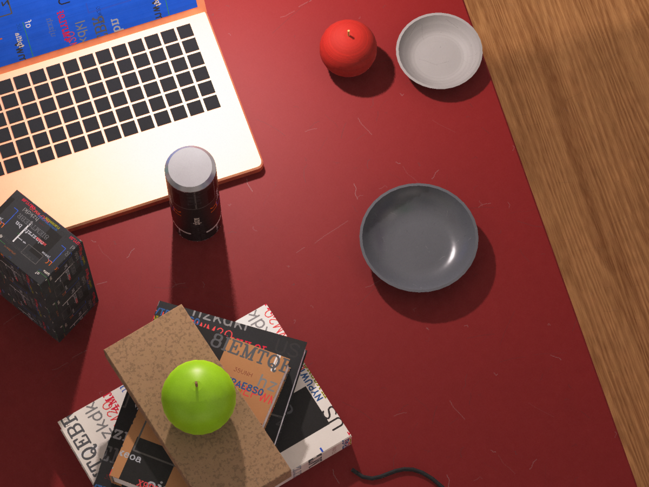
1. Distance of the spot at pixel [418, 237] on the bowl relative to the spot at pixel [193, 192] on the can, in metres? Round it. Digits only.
0.3
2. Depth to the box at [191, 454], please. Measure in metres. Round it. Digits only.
2
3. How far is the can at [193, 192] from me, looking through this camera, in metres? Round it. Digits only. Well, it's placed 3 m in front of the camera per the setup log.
3
